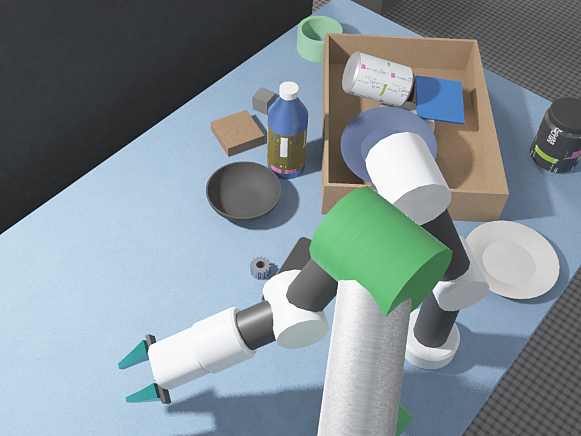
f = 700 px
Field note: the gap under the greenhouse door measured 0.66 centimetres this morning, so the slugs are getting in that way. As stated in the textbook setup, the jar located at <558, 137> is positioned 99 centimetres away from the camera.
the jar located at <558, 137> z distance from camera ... 99 centimetres
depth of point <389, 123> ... 102 centimetres
